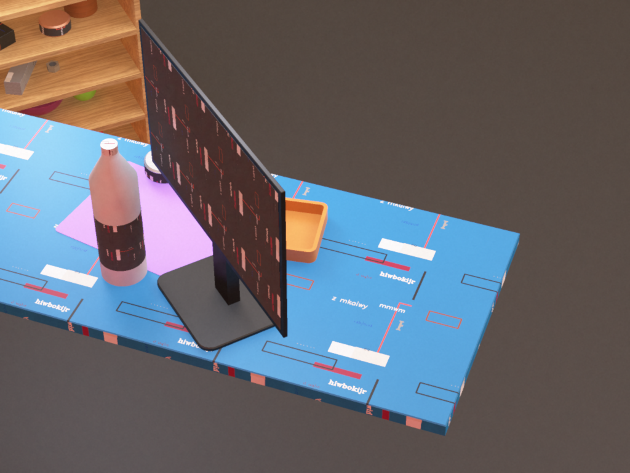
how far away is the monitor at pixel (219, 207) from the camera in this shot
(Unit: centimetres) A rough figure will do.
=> That's 253 cm.
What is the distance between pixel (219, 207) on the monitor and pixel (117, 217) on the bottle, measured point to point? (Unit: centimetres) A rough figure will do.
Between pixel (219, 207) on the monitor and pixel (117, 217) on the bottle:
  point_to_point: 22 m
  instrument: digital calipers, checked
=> About 22 cm, going by the photo. Is 22 m a typo?
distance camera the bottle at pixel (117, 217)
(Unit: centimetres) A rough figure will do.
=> Close to 264 cm.
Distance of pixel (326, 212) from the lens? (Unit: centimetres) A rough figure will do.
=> Its depth is about 288 cm.
